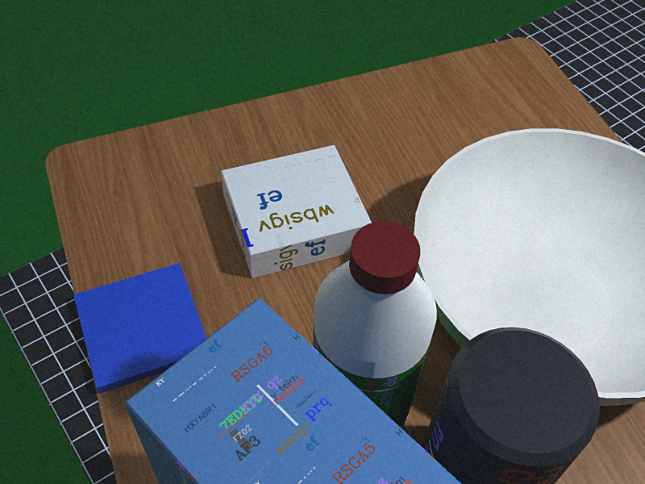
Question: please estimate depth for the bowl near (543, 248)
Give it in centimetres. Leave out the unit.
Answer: 52

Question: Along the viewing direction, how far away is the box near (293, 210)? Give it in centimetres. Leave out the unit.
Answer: 50

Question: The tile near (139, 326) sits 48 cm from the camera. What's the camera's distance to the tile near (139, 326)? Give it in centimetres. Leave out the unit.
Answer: 48

